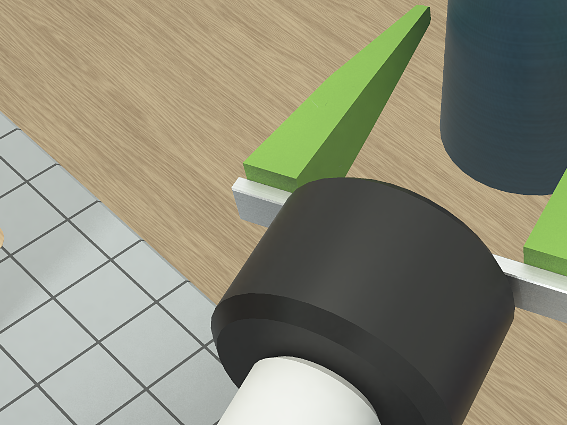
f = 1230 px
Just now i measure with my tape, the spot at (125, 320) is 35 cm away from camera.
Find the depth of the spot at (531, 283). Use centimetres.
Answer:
27.3 cm
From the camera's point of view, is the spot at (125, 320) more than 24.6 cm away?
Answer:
yep
